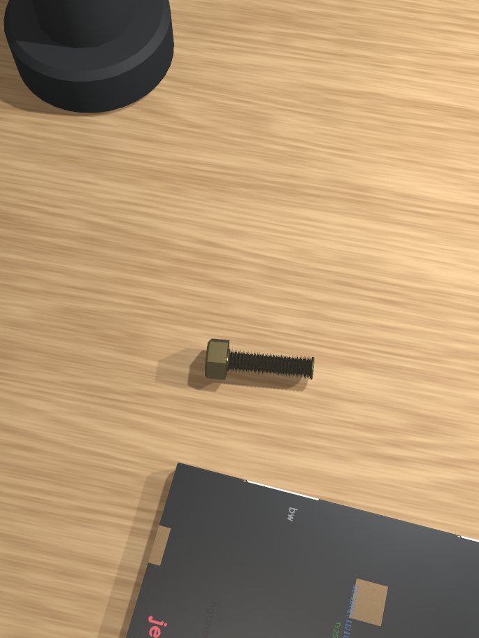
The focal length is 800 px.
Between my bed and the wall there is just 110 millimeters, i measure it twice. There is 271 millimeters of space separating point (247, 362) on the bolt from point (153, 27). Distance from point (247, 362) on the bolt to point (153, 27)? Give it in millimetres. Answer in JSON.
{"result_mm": 271}
